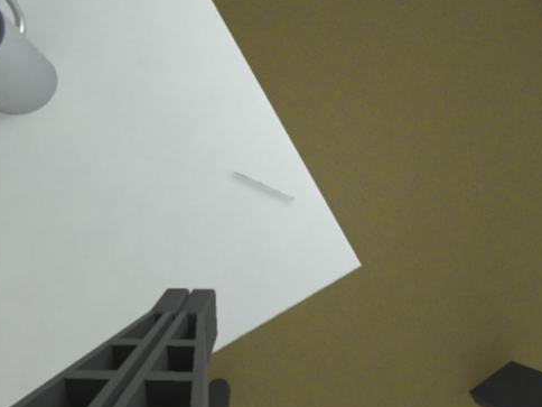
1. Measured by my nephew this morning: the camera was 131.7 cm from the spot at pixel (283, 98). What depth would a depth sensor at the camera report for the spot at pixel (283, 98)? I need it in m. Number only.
1.317
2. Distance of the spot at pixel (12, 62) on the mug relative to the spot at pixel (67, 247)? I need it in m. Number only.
0.192
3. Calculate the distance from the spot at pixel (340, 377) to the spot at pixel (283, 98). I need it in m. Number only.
1.176
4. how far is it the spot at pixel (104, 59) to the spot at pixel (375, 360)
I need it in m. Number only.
1.265
